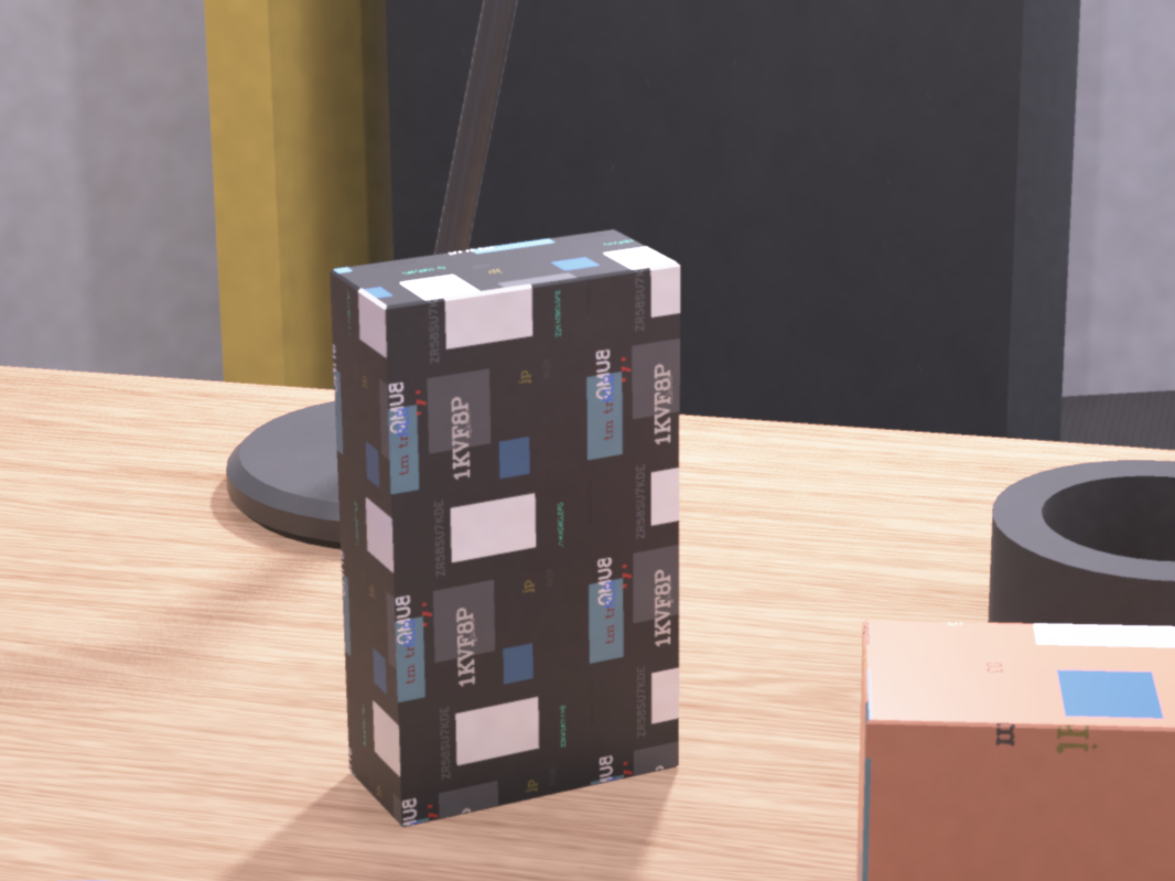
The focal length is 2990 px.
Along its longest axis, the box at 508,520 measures 16.1 cm.
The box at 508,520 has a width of 9.8 cm.
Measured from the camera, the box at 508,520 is 84.2 cm away.
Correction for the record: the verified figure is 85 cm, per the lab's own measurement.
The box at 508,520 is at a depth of 85 cm.
